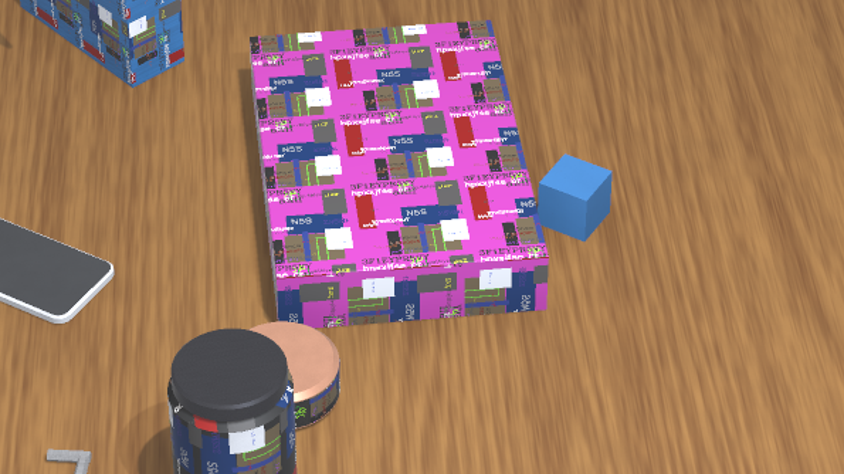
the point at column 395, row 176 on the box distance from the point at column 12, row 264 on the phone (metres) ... 0.3
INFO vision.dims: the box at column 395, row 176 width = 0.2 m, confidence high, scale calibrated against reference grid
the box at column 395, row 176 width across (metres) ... 0.2
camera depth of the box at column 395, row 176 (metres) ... 1.93
